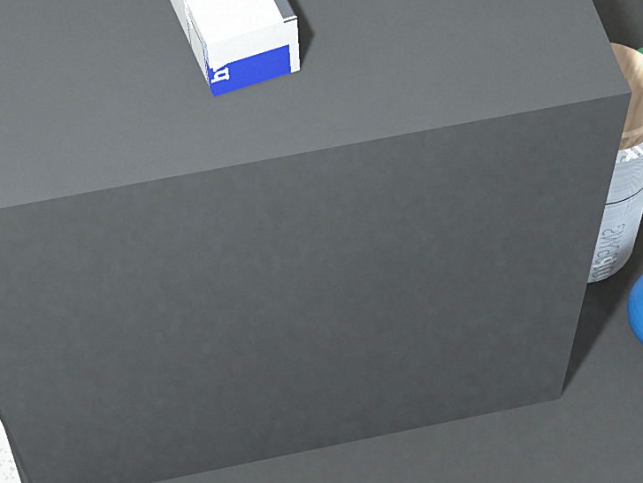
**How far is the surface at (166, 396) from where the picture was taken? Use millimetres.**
775

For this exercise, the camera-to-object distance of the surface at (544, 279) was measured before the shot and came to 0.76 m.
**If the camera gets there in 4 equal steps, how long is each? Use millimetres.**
190

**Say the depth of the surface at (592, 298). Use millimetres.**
917

